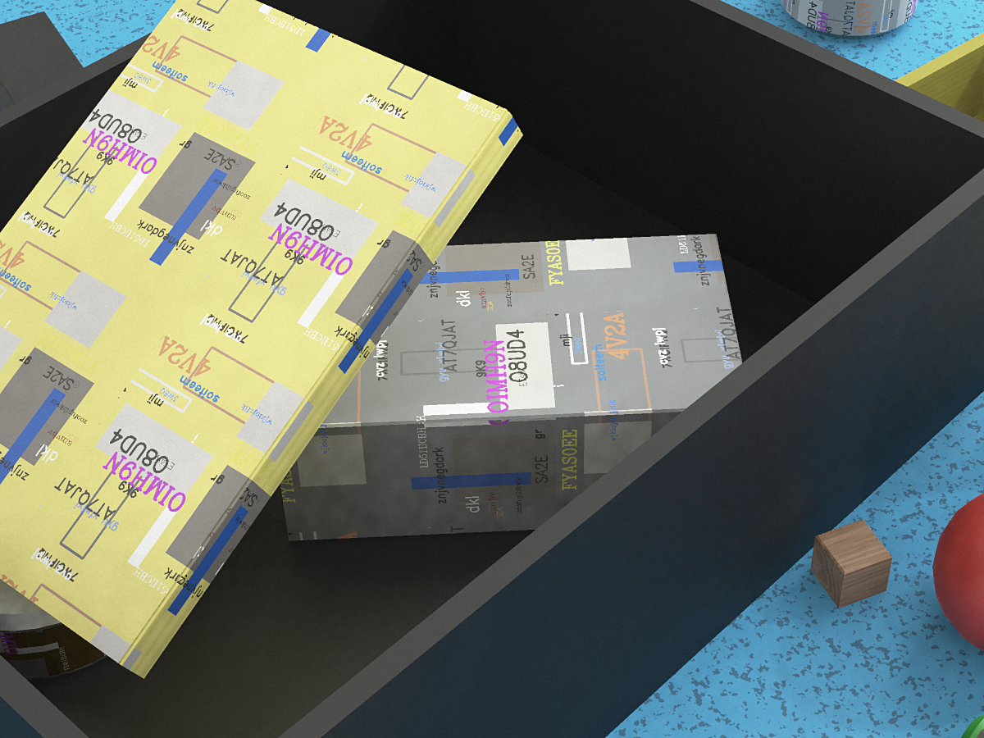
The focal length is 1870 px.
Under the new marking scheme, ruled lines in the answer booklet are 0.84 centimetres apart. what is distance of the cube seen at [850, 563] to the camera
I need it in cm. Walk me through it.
Physical size: about 2.8 cm
Edges: (815, 576), (887, 549)
Size in pixels = sqrt((887 - 815)^2 + (576 - 549)^2) = 77 px
Depth = focal length * physical size / size in pixels = 1870 * 2.8 / 77 = 68.0 cm
